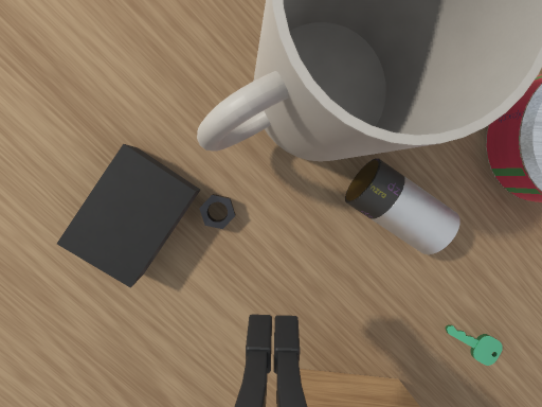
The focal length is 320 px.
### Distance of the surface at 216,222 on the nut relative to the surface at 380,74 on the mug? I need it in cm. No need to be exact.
14 cm

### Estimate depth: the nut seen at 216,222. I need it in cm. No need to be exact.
20 cm

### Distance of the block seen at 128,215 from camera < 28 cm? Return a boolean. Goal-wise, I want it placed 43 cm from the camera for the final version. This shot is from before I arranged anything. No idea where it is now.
true

